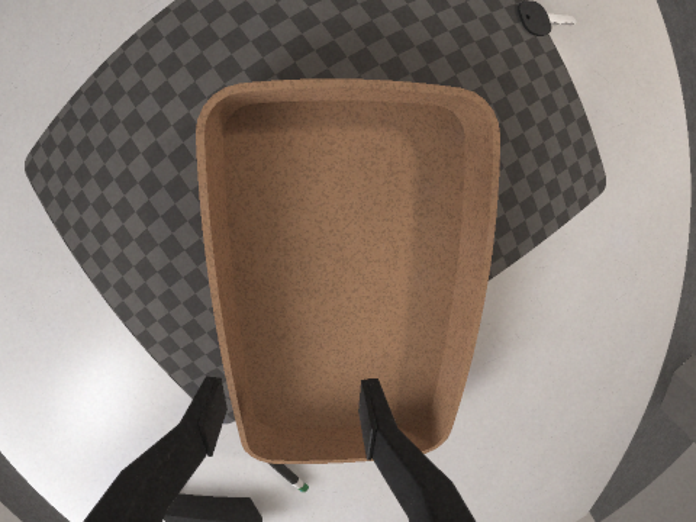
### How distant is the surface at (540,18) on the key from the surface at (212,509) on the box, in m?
It comes to 0.53 metres.

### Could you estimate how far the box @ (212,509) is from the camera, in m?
That's 0.254 metres.

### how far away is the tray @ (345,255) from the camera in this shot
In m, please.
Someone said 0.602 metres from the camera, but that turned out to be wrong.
It's about 0.197 metres away.

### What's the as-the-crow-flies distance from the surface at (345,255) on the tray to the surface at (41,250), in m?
The distance is about 0.239 metres.

